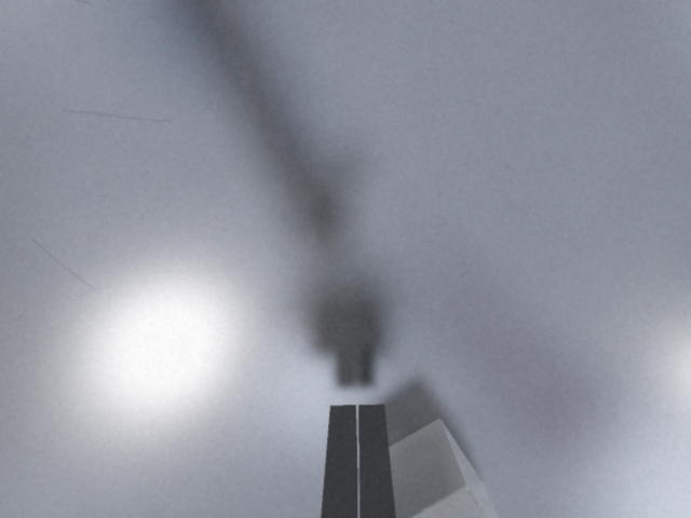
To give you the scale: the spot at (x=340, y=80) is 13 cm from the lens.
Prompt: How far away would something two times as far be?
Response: 26 cm

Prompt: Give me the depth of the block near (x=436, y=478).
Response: roughly 12.8 cm

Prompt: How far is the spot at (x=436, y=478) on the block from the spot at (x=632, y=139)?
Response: roughly 11.5 cm

